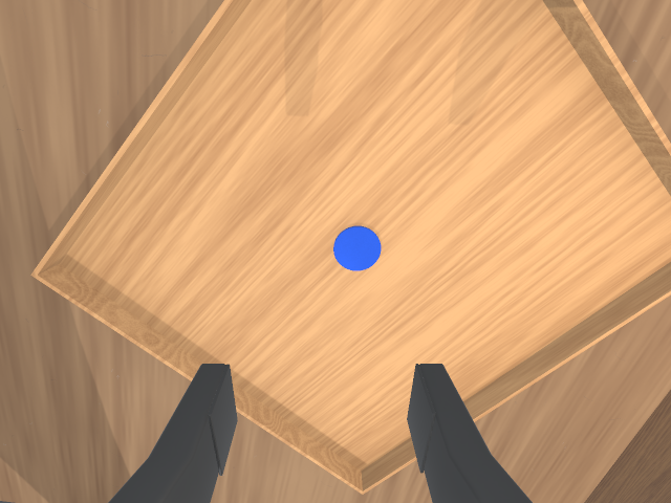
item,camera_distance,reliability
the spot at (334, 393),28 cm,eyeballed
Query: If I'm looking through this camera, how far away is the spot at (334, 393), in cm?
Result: About 21.7 cm.
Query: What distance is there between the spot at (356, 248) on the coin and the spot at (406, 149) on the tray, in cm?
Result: ~5.6 cm
